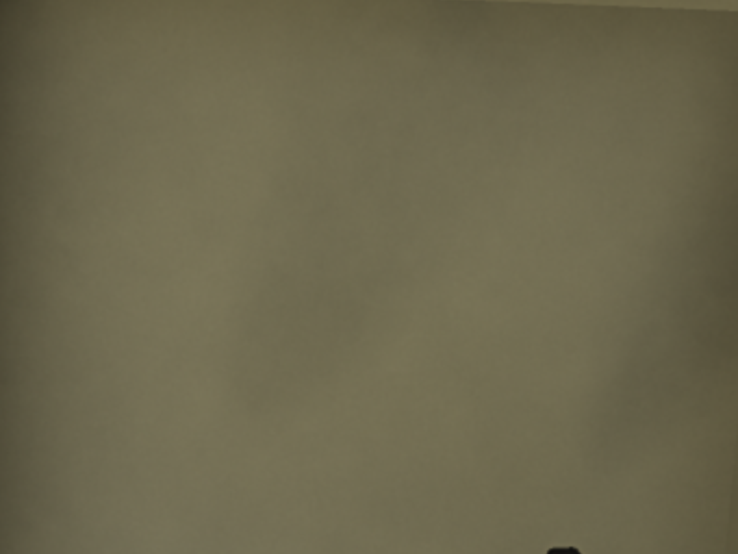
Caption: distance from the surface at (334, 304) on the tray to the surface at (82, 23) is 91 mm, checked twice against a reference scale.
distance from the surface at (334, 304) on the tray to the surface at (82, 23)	91 mm
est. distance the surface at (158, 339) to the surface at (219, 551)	55 mm
